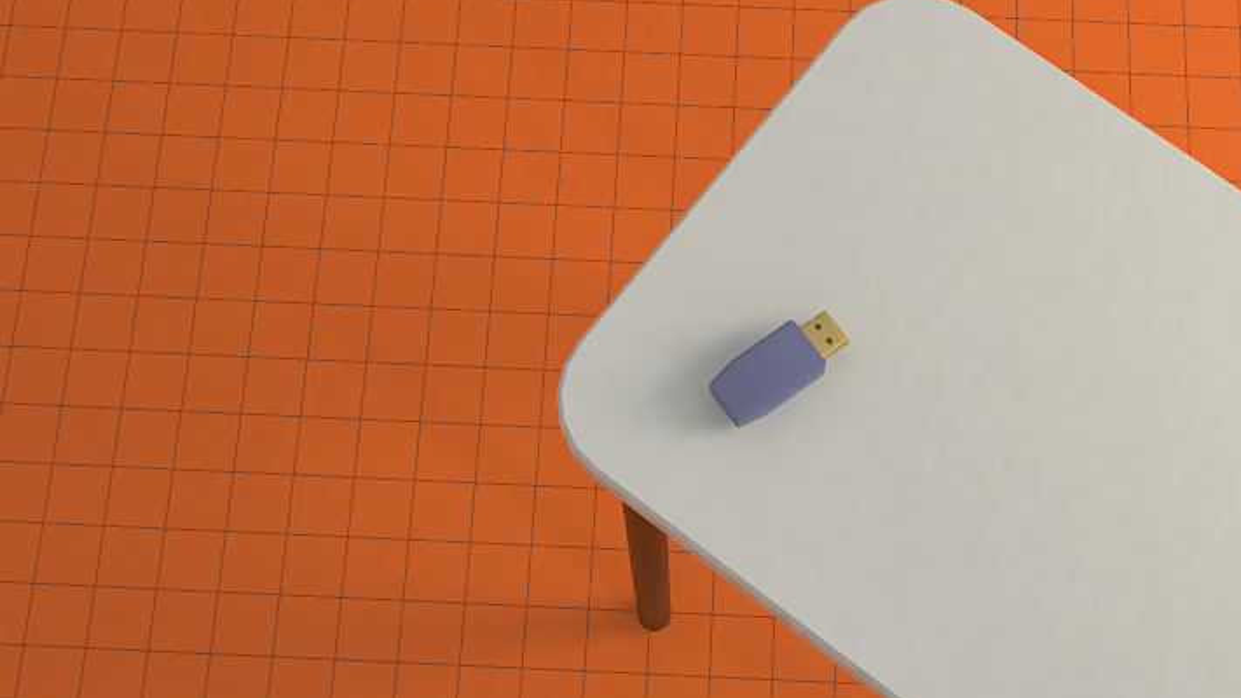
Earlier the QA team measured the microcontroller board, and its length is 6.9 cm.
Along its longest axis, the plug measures 2.9 cm.
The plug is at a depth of 37.4 cm.
